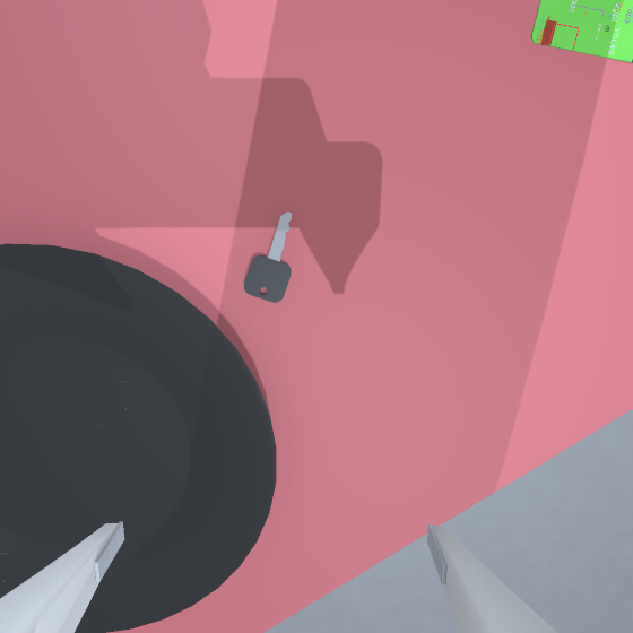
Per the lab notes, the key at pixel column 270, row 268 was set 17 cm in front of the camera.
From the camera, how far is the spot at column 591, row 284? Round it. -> 18 cm
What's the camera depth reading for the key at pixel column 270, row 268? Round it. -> 17 cm
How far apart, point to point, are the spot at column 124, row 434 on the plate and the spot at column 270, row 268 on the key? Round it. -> 10 cm
